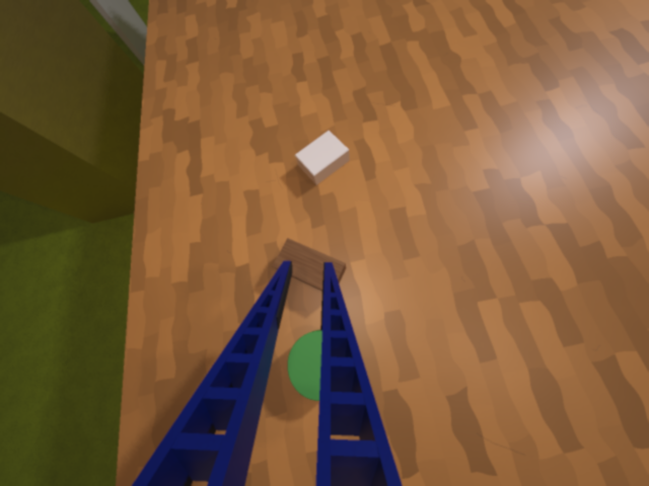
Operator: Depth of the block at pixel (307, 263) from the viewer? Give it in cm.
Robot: 17.6
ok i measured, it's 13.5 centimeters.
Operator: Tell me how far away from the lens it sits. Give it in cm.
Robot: 13.5
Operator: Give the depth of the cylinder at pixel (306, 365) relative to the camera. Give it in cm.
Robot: 11.8
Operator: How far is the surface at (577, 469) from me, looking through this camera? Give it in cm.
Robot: 10.7
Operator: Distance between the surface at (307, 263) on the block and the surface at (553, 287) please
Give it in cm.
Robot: 13.5
